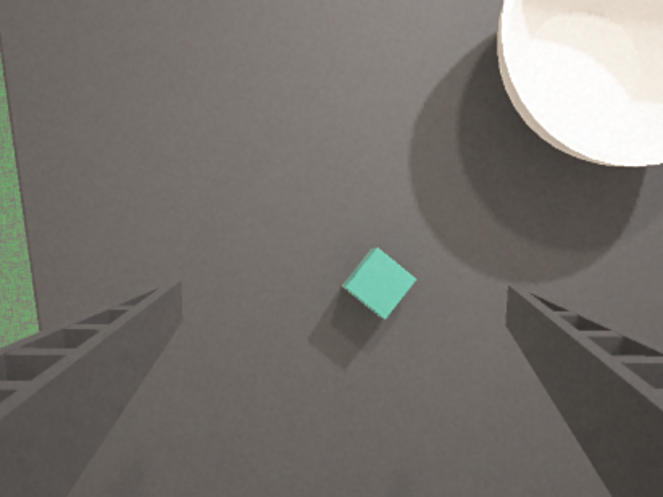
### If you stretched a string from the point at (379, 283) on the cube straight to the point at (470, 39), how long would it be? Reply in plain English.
Straight-line distance, the point at (379, 283) on the cube to the point at (470, 39): 0.117 metres.

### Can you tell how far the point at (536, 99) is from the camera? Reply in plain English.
Seen from the camera, the point at (536, 99) lies at a depth of 0.252 metres.

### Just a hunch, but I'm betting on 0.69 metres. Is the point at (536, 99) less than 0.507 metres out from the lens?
Yes.

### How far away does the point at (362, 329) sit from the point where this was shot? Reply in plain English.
The camera sees the point at (362, 329) at a depth of 0.249 metres.

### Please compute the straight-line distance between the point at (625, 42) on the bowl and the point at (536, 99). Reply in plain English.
The 3D distance between the point at (625, 42) on the bowl and the point at (536, 99) comes to 0.049 metres.

